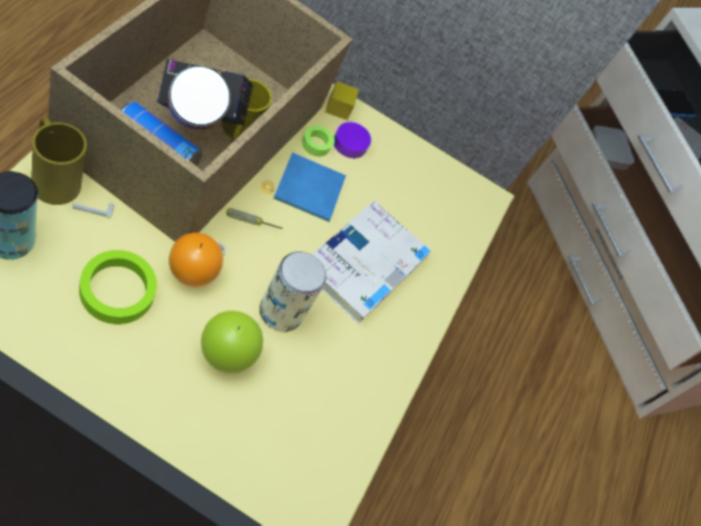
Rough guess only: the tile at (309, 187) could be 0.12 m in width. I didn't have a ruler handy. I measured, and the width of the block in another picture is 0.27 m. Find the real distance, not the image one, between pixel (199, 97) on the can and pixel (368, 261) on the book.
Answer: about 0.35 m
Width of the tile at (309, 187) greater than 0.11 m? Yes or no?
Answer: no
